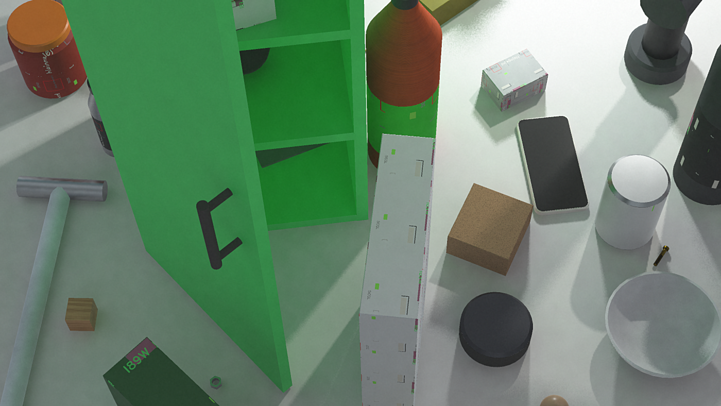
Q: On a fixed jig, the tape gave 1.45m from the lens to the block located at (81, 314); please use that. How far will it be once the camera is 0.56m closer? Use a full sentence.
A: Going by the figure you gave, it's 0.89m.
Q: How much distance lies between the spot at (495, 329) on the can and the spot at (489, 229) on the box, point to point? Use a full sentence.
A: In the real scene, the spot at (495, 329) on the can and the spot at (489, 229) on the box are separated by 0.13m, point to point.
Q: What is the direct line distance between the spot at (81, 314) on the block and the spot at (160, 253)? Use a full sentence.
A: The segment joining the spot at (81, 314) on the block and the spot at (160, 253) has a length of 0.12m.
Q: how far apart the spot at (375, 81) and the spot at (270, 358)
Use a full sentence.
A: Taking depth into account, the spot at (375, 81) and the spot at (270, 358) are 0.34m apart.
